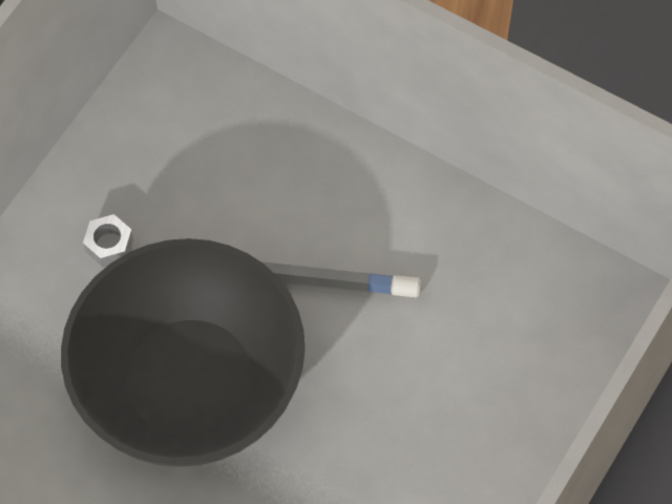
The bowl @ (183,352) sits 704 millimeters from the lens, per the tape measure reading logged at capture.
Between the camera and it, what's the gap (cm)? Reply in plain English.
It's 70.4 cm away.
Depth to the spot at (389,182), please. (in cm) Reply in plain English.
That's 73.3 cm.
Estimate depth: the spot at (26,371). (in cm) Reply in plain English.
70.6 cm.
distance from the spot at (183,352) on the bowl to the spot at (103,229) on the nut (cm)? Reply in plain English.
It comes to 5.4 cm.
